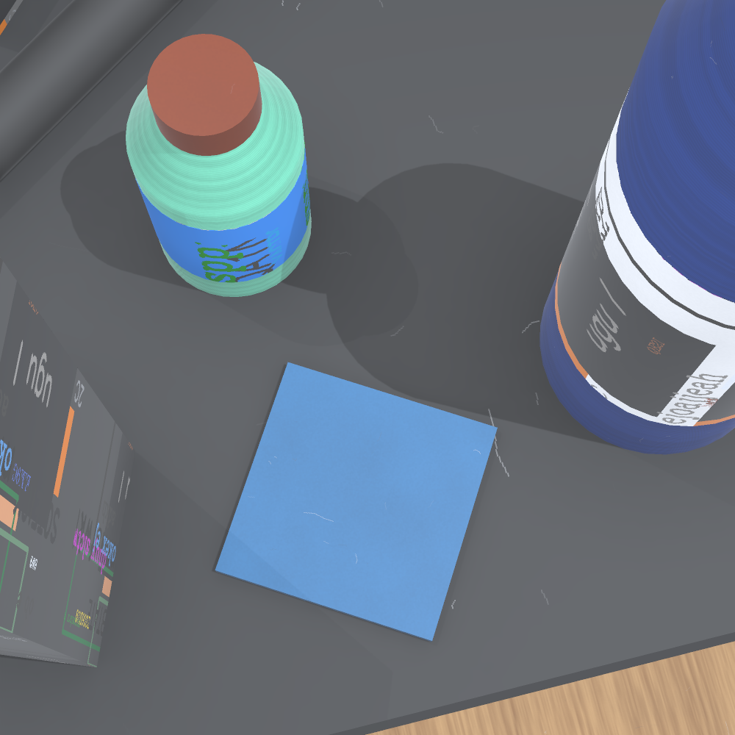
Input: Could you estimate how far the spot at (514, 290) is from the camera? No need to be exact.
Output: 0.49 meters
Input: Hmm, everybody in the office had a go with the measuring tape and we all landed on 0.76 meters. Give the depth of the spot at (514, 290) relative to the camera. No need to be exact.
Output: 0.76 meters
